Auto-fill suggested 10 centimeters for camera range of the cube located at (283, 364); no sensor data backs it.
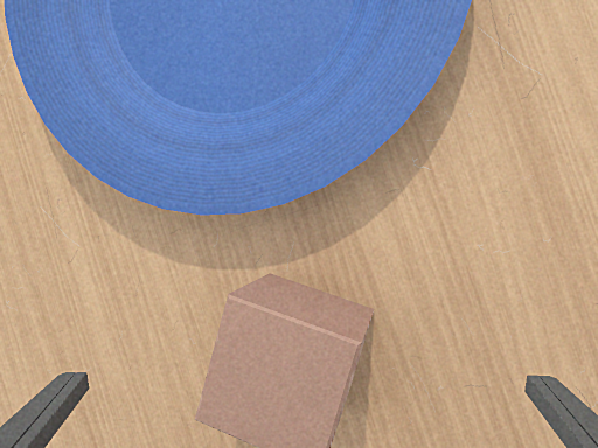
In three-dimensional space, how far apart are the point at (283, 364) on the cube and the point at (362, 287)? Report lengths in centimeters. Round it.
5
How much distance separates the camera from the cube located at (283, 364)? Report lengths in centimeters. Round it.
13
